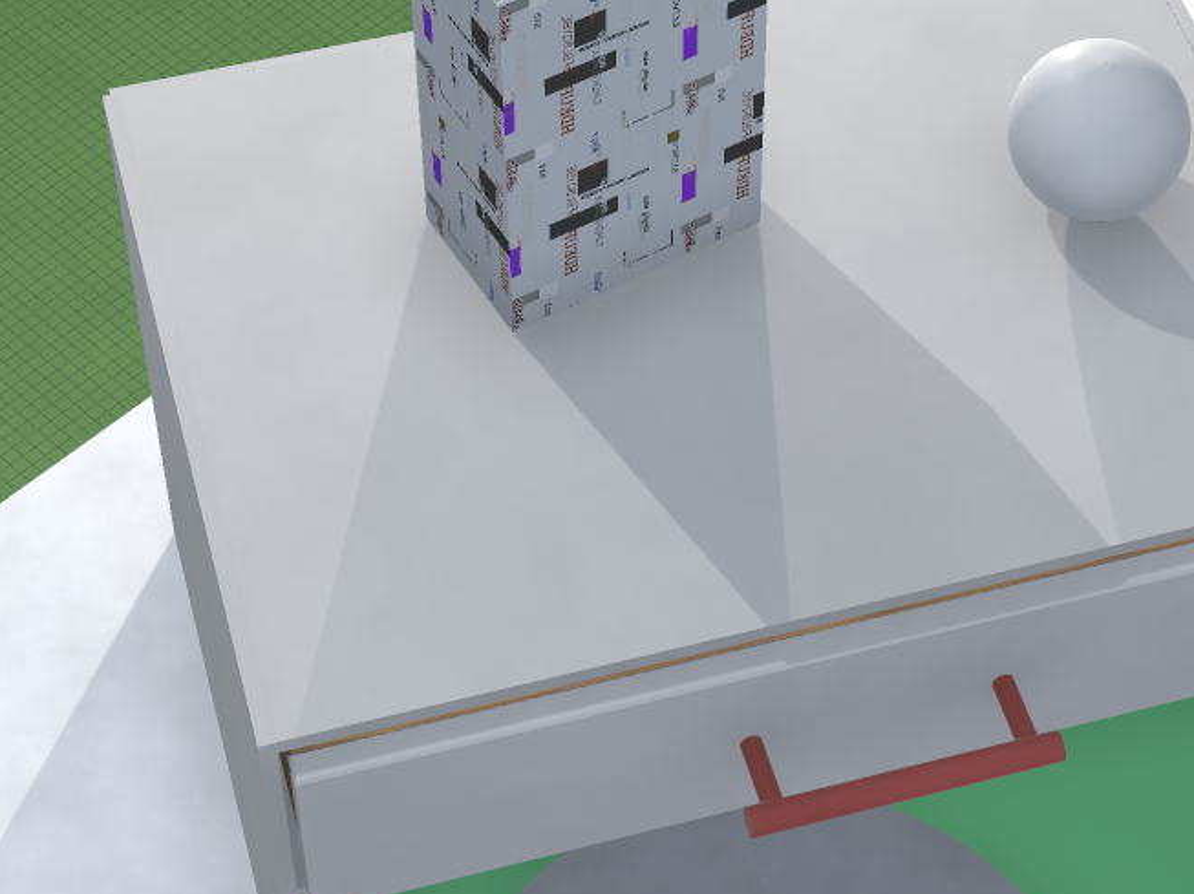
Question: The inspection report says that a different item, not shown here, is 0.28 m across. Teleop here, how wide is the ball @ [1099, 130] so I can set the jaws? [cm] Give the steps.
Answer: Distance ≈ 122.8 cm
Edges: (1017, 89), (1180, 170)
Size in pixels = √((1180 − 1017)² + (170 − 89)²) = 182 px
Focal length ≈ 3430 px
Real size = distance × size in pixels / focal length = 122.8 × 182 / 3430 = 6.5 cm
